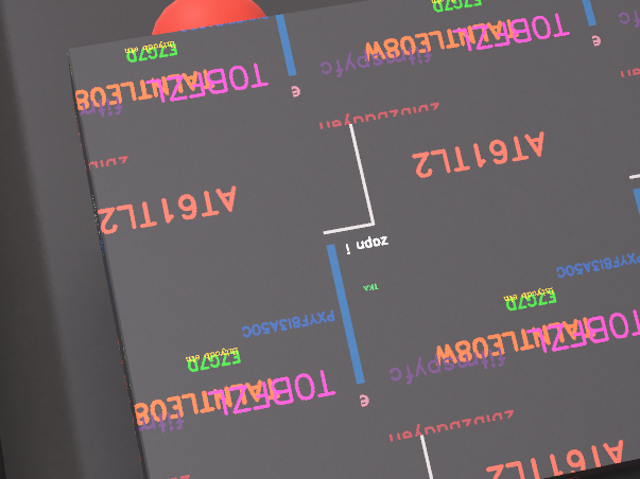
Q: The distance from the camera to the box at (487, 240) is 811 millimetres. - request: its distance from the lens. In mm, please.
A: 811
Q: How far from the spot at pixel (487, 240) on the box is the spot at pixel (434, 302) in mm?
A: 45
